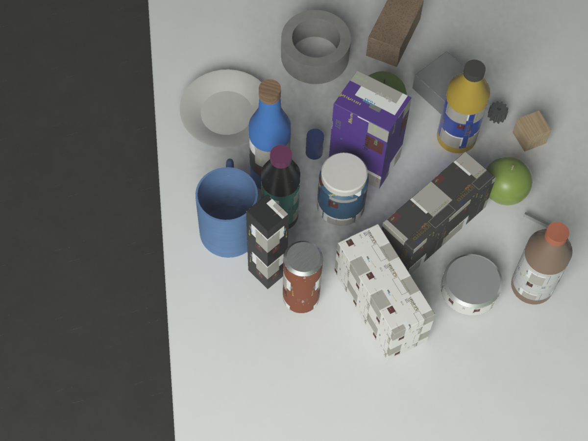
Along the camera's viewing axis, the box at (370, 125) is 1.62 meters out.
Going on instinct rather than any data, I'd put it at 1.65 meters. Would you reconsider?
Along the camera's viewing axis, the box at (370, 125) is 1.62 meters out.
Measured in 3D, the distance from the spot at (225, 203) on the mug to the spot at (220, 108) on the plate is 0.18 meters.
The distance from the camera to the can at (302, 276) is 1.54 meters.
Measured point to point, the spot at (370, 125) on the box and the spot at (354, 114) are 0.03 meters apart.
